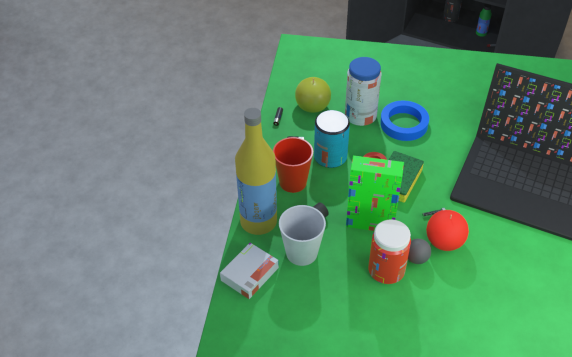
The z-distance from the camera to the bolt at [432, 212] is 1.5 metres.
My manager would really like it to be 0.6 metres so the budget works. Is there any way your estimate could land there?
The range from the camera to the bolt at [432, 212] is 1.5 metres.
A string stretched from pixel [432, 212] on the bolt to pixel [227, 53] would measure 1.7 metres.
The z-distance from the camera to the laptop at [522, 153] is 1.6 metres.
